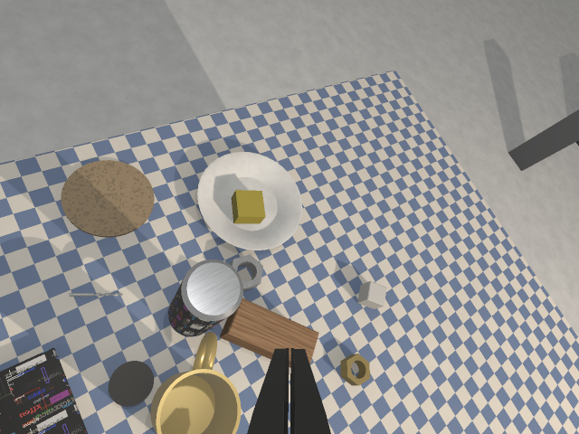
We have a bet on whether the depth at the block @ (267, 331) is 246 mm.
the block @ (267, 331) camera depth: 406 mm.
